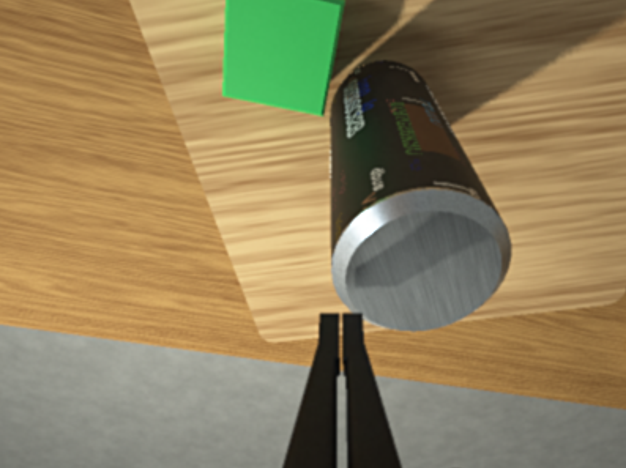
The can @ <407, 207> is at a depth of 11.3 cm.
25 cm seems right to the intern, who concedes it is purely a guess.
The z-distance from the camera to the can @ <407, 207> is 11.3 cm.
